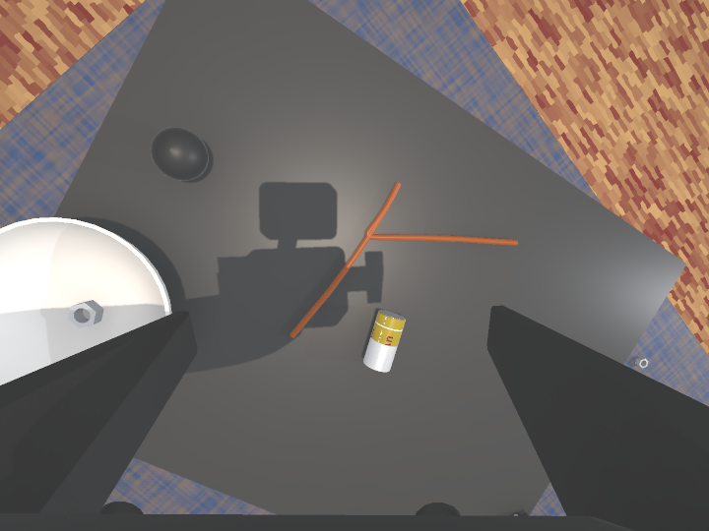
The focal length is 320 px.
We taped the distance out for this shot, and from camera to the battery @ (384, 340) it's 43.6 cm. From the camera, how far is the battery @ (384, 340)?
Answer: 43.6 cm
